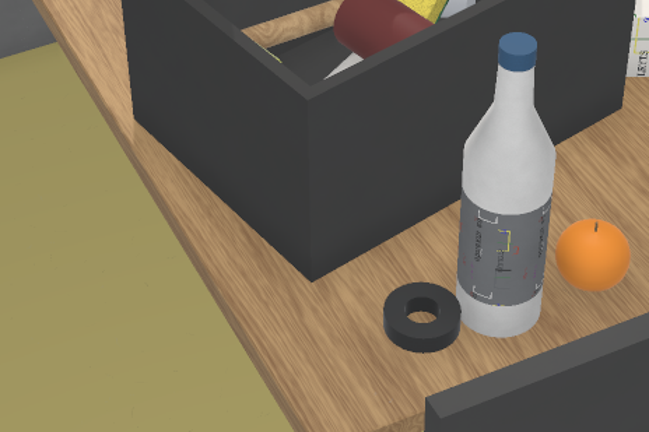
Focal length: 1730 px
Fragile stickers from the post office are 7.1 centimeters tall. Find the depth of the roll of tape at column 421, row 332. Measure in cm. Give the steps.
Real size ≈ 6.8 cm
Edge pixels: (383, 318), (460, 318)
Size in the image = 460 - 383 = 77 px
Depth = focal length × real size / size in the image = 1730 × 6.8 / 77 = 152.8 cm
